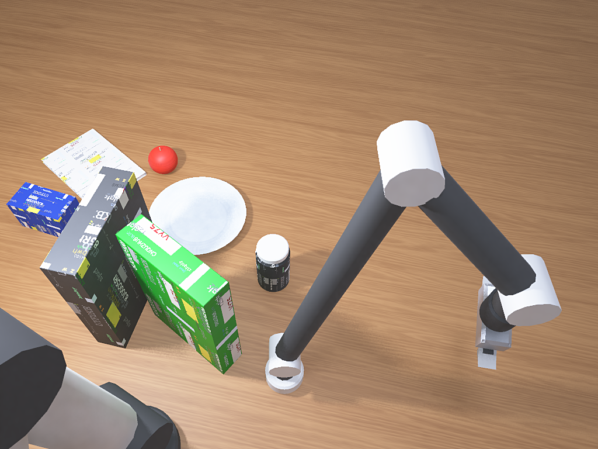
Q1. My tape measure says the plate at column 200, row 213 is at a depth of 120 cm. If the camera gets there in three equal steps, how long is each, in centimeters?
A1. 40

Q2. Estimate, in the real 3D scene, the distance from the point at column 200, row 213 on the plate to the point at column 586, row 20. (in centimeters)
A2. 154.1

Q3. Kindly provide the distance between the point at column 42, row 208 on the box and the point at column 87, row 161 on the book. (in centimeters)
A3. 22.4

